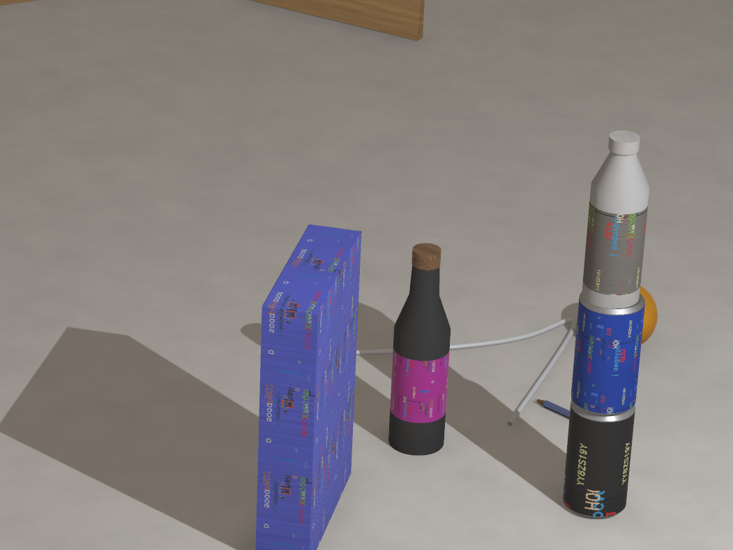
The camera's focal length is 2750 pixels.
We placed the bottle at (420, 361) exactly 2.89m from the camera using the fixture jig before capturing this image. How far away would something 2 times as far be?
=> 5.78m
